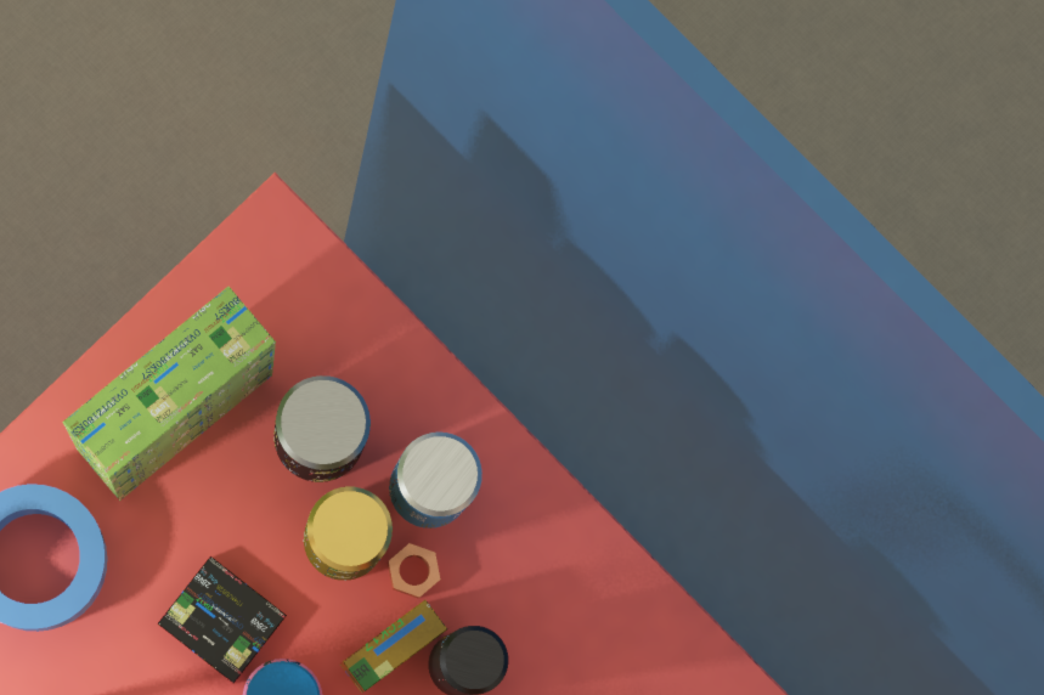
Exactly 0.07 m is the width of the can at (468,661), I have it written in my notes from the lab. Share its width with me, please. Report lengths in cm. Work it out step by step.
Real span ≈ 7.0 cm (your figure)
Answer: 7.0 cm
